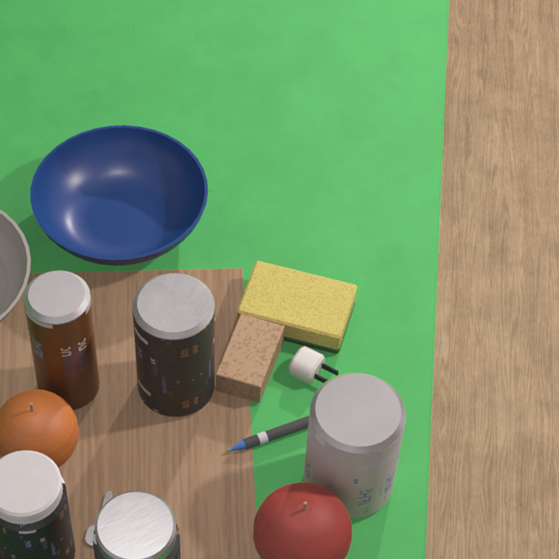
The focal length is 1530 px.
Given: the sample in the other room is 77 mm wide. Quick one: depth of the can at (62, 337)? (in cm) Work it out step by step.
Real size ≈ 5.2 cm
Edges: (30, 344), (94, 337)
Apparent size = √((94 − 30)² + (344 − 337)²) = 64 px
Distance from the camera = focal length × real size / apparent size = 1530 × 5.2 / 64 = 124.3 cm
